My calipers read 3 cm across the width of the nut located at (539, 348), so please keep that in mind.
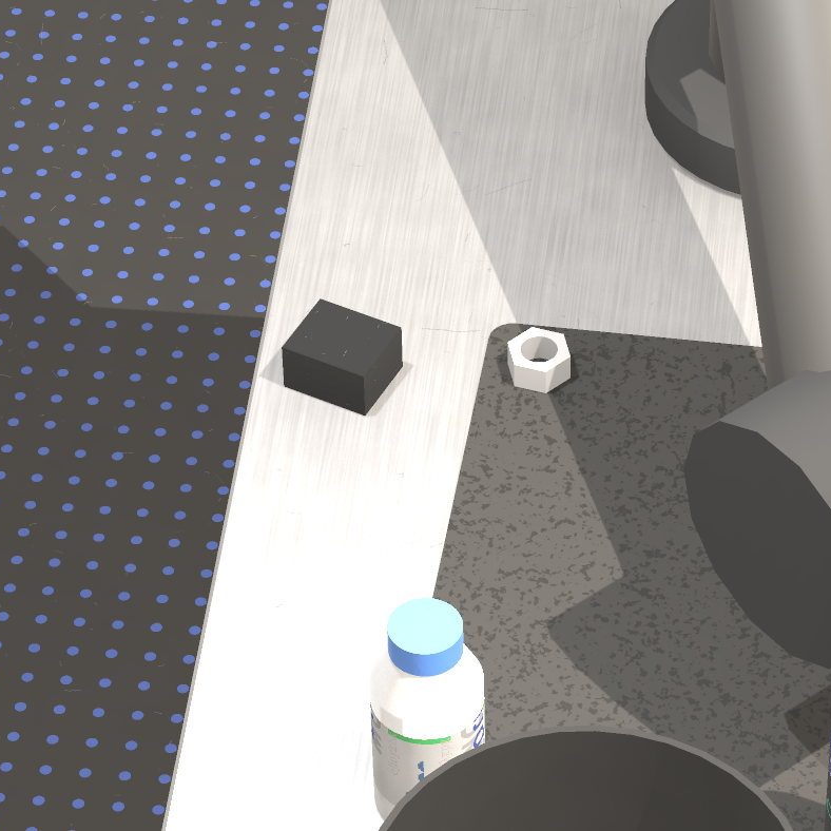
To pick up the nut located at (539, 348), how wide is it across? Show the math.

Actual size = 3.0 cm (from the question)
So the width is 3.0 cm.
